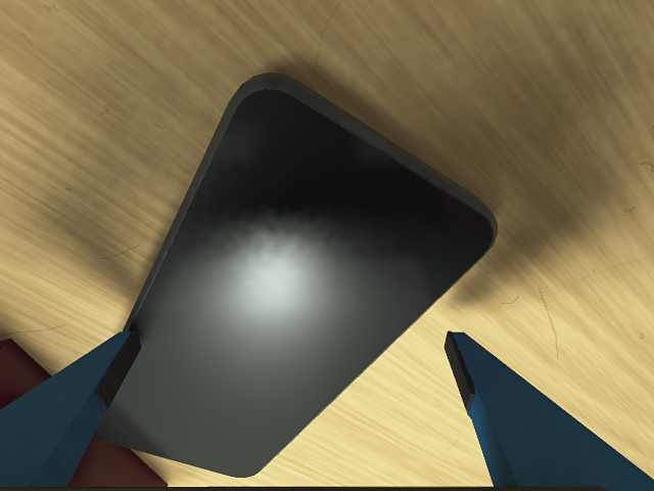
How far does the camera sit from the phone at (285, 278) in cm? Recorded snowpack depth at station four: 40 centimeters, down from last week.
About 10.6 centimeters.
